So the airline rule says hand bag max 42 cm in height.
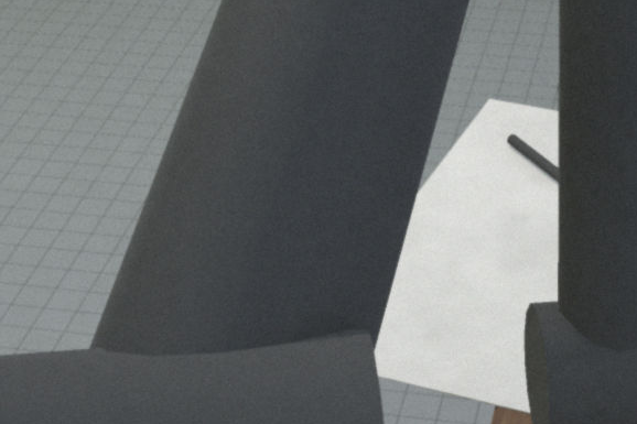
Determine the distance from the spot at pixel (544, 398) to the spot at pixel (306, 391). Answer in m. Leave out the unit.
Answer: 0.414
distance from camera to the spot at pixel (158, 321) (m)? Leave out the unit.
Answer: 0.247
